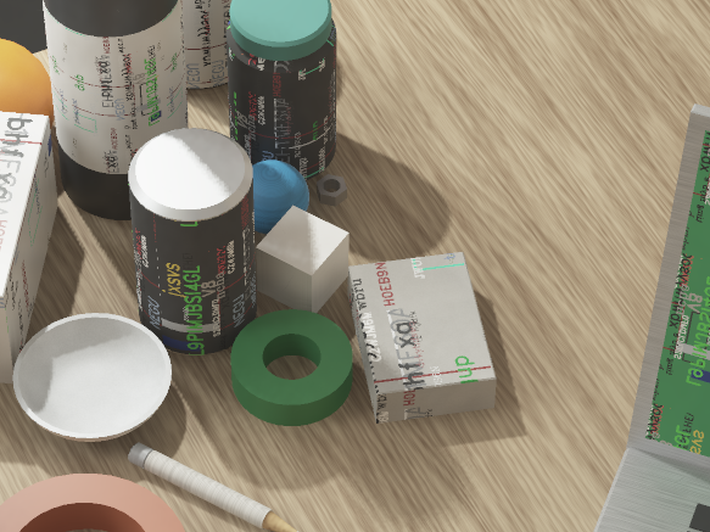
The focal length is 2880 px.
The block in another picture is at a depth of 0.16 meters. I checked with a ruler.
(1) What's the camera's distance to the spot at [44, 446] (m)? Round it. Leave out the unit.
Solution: 1.6
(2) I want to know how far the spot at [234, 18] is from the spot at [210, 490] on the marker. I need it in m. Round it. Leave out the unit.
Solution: 0.3
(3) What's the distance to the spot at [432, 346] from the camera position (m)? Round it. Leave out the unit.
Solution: 1.6
